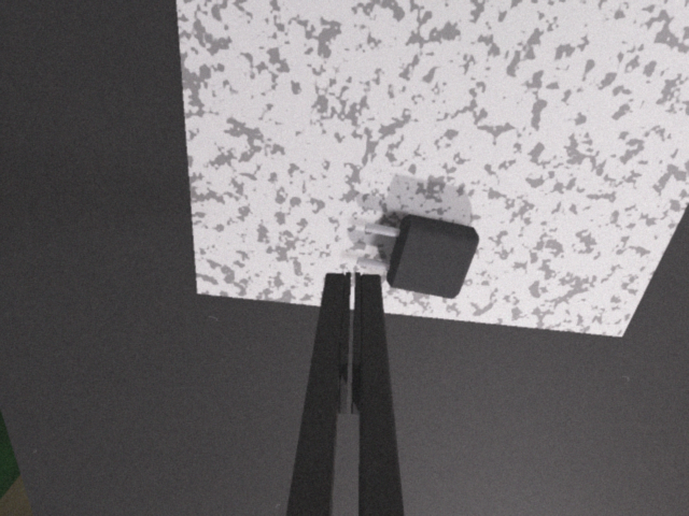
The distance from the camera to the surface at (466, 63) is 6.9 inches.
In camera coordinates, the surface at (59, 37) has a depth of 7 inches.
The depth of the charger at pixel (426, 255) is 7.9 inches.
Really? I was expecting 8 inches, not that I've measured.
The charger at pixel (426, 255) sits 7.9 inches from the camera.
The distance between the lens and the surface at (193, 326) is 9.6 inches.
